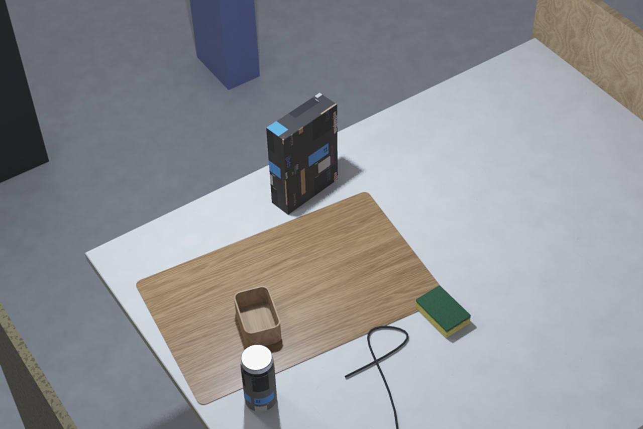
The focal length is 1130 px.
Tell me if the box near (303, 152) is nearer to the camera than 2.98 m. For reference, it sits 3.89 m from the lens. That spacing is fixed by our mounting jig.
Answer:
no
